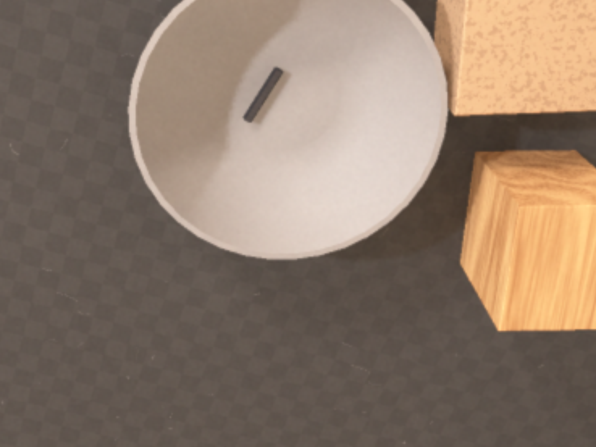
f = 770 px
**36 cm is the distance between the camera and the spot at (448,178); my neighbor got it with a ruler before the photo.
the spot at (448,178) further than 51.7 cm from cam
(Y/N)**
N

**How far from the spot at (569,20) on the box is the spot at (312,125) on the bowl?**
It comes to 11 cm.

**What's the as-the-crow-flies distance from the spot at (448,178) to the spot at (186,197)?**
I get 12.2 cm.

